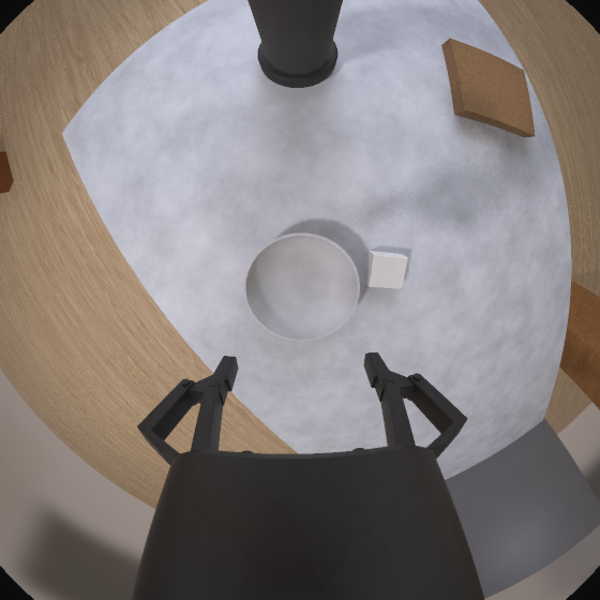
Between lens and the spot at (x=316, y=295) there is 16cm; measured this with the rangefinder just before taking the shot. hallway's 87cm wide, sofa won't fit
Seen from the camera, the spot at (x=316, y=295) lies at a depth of 16cm.
